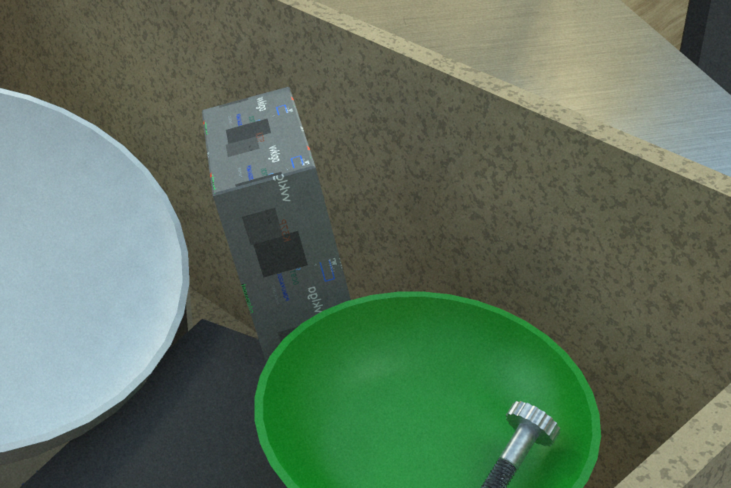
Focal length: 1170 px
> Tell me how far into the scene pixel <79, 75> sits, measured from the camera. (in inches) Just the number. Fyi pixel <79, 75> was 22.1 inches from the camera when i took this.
22.1
